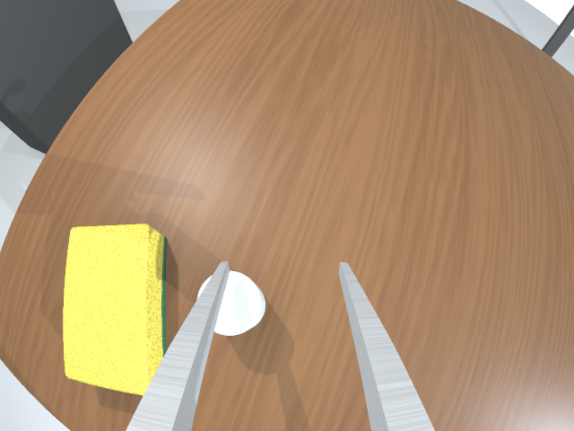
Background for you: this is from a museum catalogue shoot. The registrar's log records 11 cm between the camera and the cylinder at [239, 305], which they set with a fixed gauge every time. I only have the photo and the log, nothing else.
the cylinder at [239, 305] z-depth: 11 cm.
